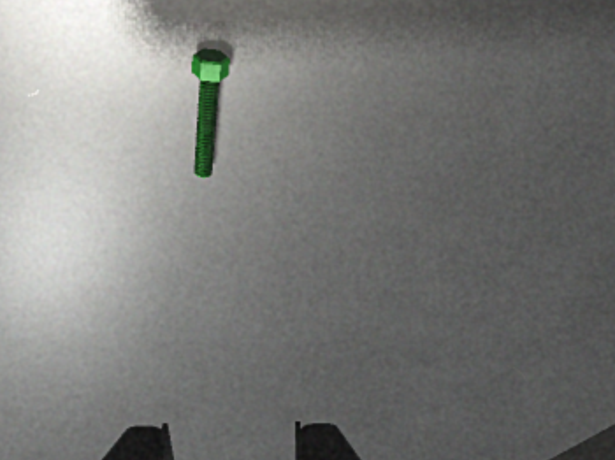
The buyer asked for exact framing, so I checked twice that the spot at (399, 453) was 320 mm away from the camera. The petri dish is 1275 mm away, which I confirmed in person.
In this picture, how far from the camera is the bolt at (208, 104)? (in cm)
20.3 centimetres
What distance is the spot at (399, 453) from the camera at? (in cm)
32 centimetres
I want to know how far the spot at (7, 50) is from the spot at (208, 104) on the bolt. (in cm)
5.5 centimetres
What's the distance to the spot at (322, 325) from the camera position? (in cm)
26.8 centimetres
